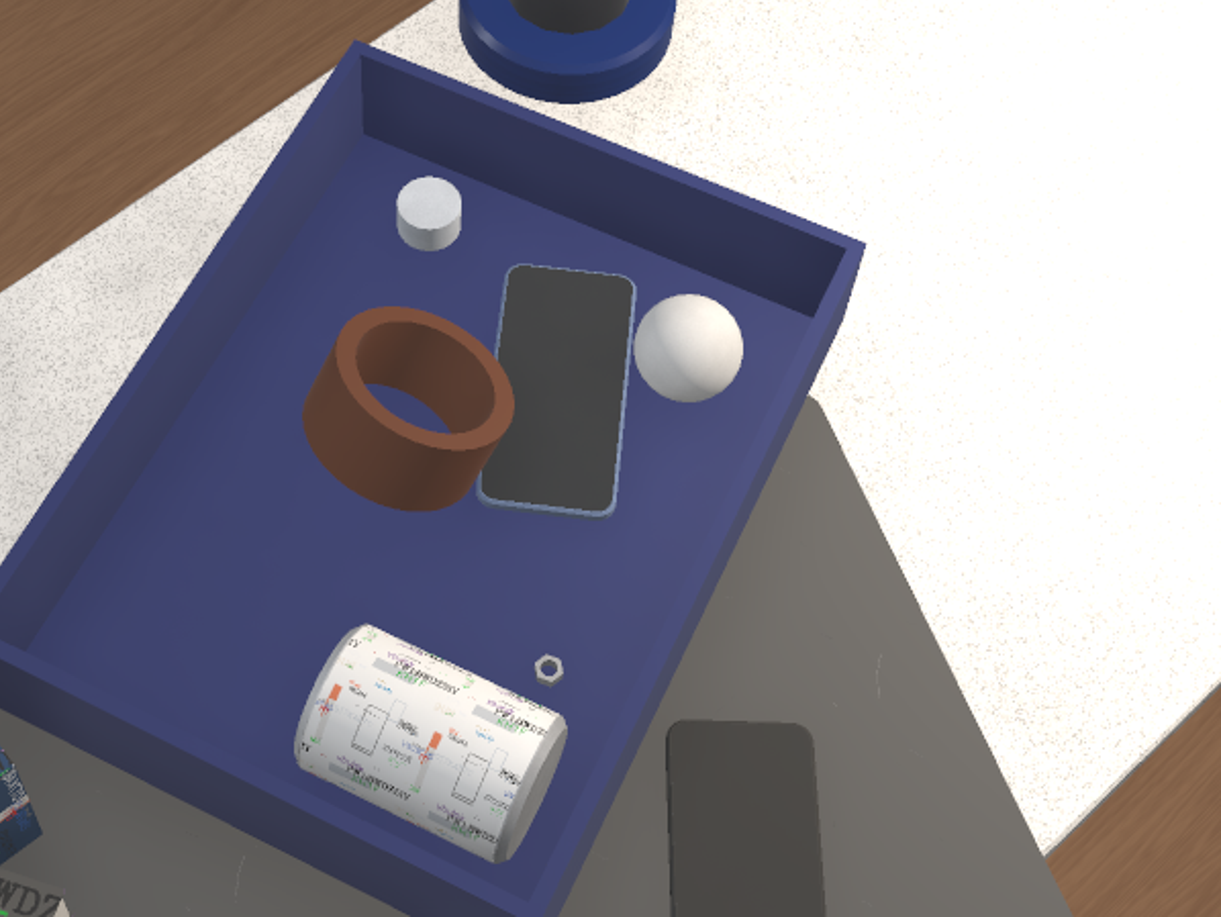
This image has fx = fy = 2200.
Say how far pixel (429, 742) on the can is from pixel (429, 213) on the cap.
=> 33 cm.
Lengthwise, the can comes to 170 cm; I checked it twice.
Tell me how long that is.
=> Roughly 11 cm. The 170 cm figure must have the wrong number or unit.
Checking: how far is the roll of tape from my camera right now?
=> 116 cm.
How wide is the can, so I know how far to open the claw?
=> 7 cm.
